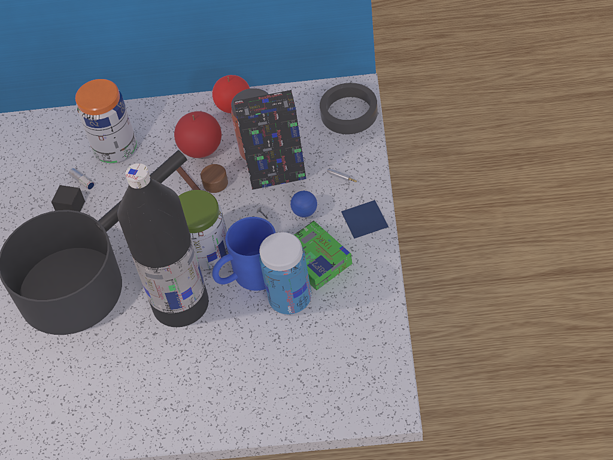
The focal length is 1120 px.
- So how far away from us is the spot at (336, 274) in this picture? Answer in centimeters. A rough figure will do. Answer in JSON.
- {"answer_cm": 172}
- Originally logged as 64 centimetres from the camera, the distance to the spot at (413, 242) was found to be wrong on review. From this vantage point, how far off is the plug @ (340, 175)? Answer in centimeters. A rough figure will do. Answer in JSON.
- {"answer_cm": 184}
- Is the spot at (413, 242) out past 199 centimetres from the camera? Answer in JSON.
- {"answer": true}
